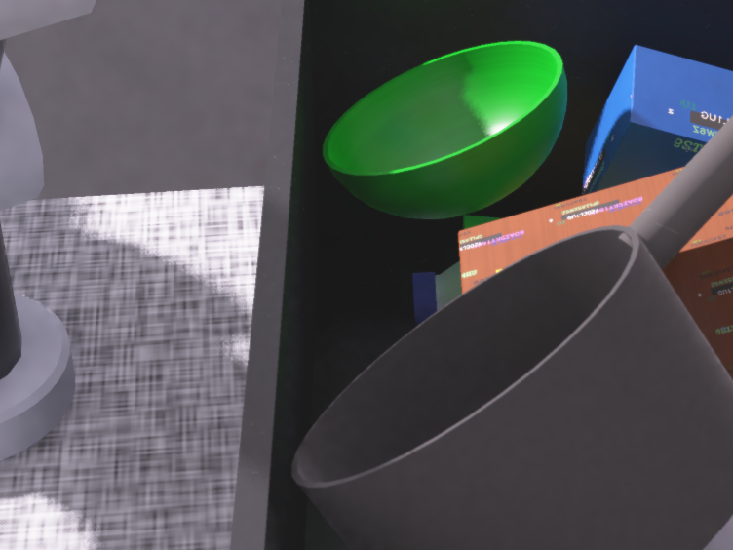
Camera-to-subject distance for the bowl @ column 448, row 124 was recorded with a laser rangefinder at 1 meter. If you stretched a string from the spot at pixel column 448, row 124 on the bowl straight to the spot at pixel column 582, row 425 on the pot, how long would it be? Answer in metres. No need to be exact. It comes to 0.41 meters.
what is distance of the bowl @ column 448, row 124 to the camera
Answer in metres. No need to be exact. No need to estimate: it's 1 meter.
